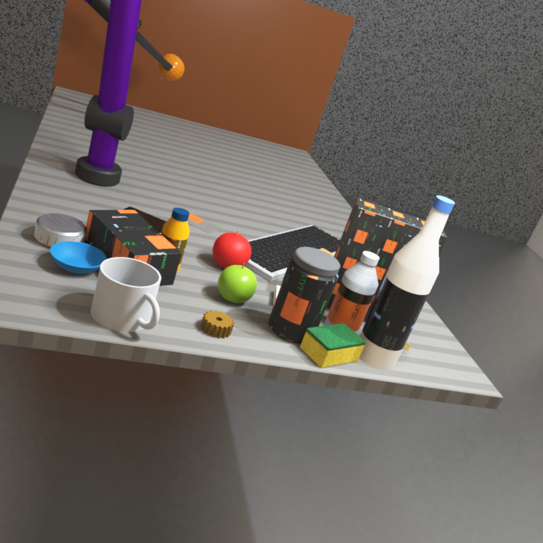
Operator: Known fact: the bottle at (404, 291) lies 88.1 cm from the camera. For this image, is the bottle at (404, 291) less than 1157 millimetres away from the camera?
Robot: yes
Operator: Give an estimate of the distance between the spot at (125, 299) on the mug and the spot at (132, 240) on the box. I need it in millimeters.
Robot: 158 millimetres
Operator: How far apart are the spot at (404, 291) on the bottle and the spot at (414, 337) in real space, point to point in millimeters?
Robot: 207 millimetres
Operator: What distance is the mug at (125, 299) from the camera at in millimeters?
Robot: 794 millimetres
